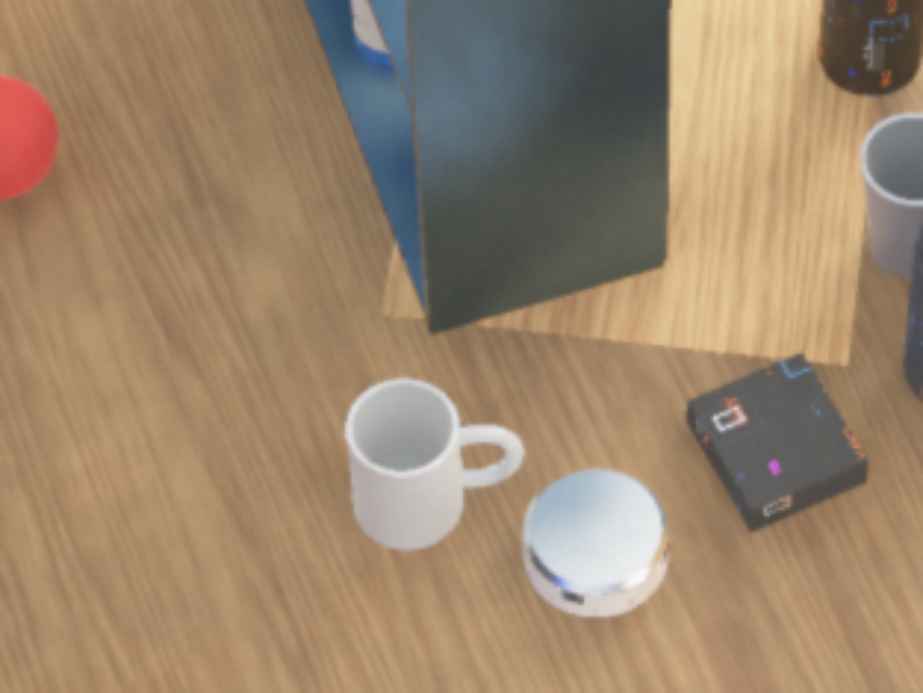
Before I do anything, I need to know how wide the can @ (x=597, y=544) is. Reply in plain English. Probably around 0.08 meters.
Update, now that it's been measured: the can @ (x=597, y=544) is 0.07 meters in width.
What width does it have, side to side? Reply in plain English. 0.07 meters
